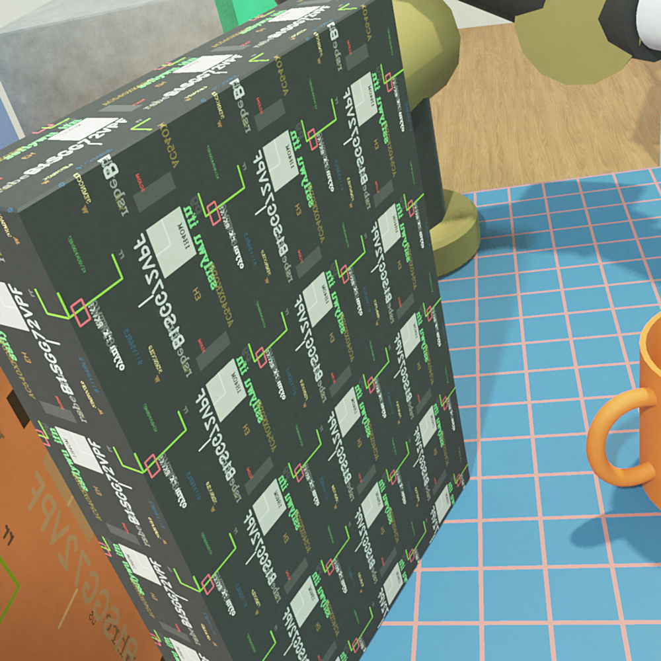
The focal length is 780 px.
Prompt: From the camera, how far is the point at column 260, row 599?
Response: 323 mm

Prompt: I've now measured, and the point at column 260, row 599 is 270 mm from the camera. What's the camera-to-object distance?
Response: 270 mm

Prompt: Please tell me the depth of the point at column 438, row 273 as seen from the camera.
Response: 580 mm

